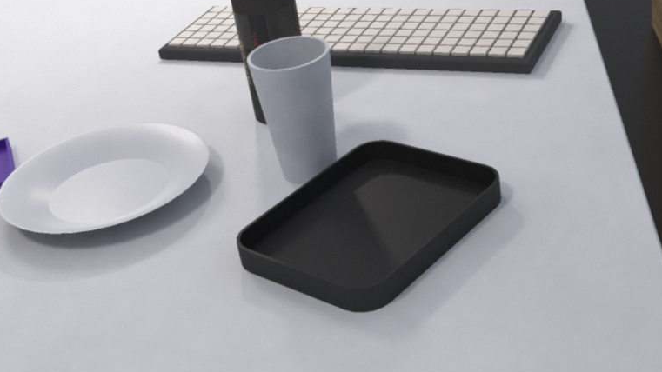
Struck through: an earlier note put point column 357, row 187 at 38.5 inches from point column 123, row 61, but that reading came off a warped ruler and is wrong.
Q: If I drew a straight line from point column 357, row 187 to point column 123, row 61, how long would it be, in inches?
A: approx. 17.9 inches
